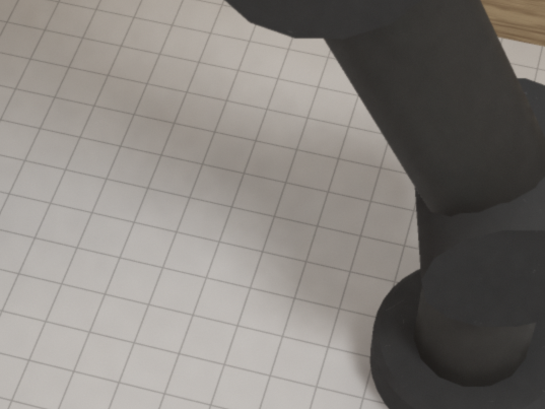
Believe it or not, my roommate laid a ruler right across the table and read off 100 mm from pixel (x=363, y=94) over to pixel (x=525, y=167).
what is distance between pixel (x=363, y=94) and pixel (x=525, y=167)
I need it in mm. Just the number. 100
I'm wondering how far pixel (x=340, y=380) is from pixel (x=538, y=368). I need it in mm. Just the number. 125
